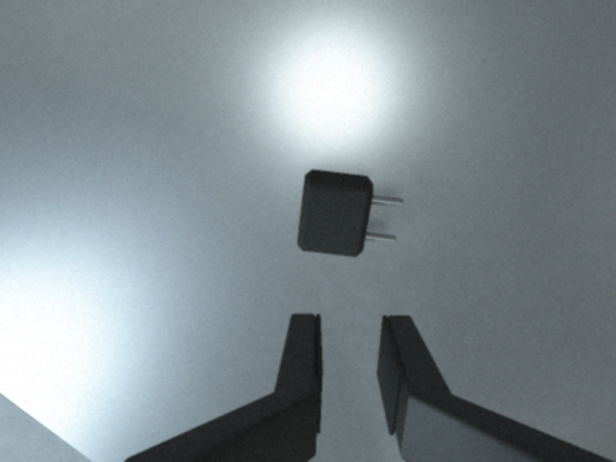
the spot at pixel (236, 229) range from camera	22cm
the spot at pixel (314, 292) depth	23.2cm
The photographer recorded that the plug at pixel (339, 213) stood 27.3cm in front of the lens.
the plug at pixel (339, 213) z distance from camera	27.3cm
